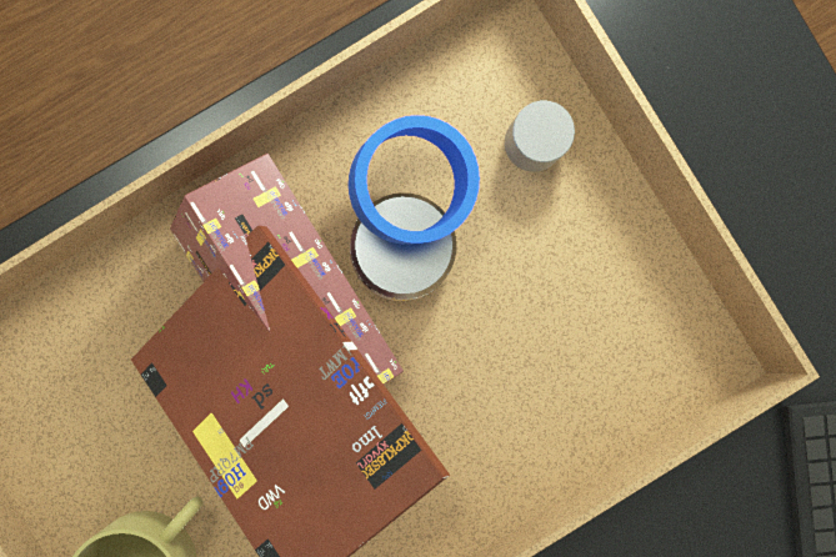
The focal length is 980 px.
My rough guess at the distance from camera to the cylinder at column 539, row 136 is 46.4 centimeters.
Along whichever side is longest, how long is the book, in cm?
22.8 centimeters
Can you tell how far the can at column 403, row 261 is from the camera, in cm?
77.7 centimeters
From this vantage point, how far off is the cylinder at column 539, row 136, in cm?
77.1 centimeters
